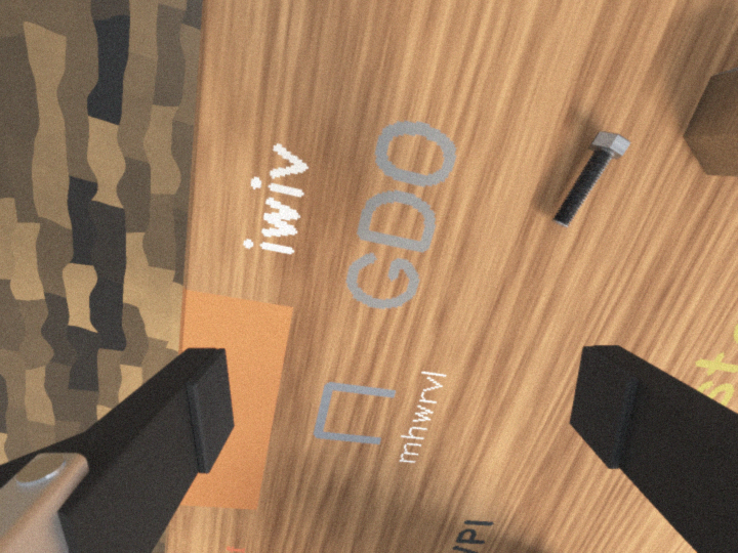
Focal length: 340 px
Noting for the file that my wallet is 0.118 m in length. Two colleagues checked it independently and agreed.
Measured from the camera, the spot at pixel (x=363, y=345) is 0.129 m away.
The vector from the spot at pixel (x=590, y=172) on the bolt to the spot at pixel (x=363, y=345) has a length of 0.096 m.
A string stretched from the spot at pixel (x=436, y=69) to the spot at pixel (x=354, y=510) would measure 0.181 m.
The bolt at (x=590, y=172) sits 0.109 m from the camera.
